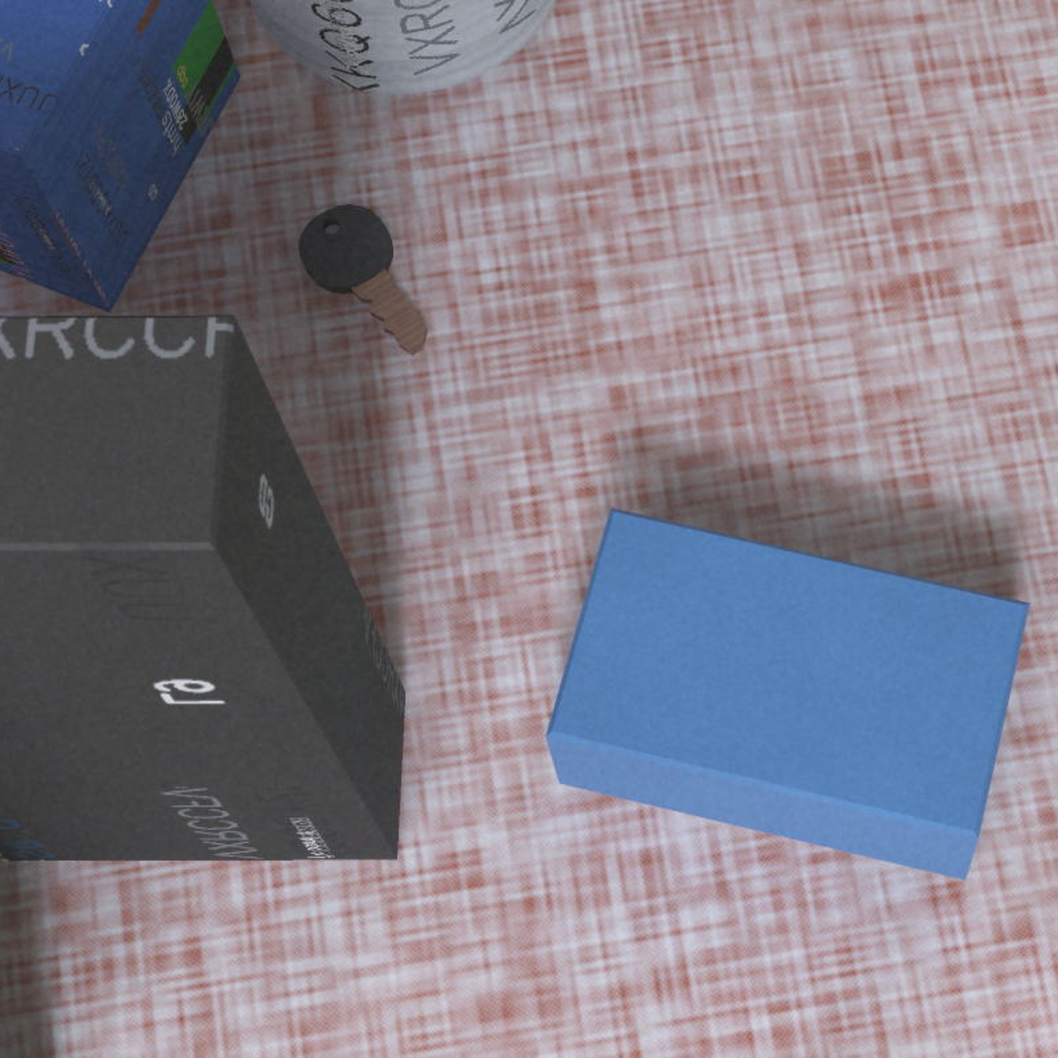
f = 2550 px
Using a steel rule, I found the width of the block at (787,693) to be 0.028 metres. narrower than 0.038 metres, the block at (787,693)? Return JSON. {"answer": true}
